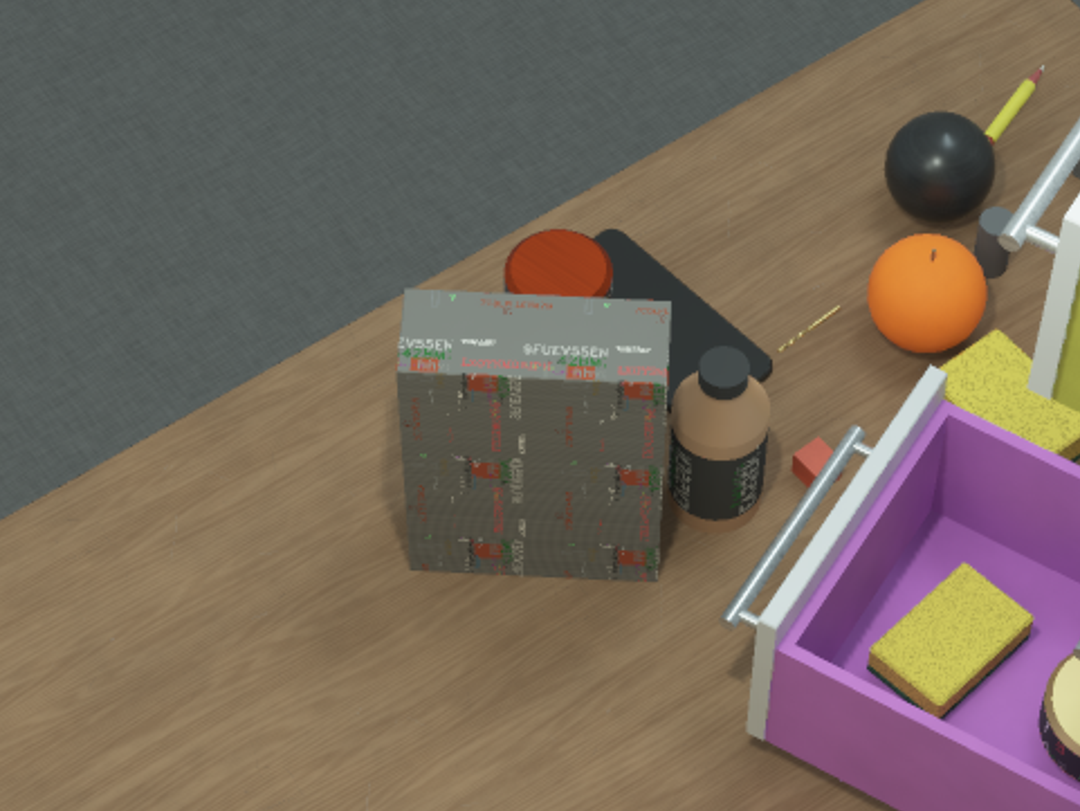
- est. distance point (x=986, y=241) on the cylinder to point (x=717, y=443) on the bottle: 0.3 m.
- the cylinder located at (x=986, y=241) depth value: 2.1 m.
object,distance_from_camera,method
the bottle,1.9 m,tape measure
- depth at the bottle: 1.9 m.
